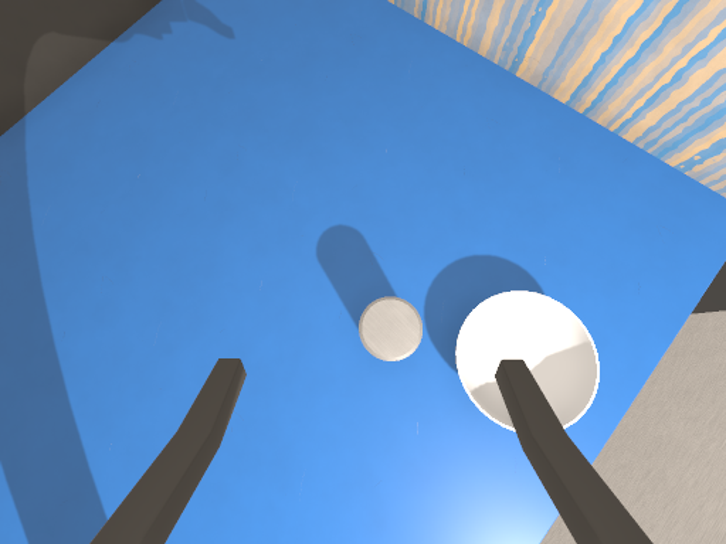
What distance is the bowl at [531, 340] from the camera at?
about 44.2 centimeters
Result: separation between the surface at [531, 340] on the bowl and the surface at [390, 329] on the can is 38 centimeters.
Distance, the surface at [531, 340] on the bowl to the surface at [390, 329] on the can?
38 centimeters
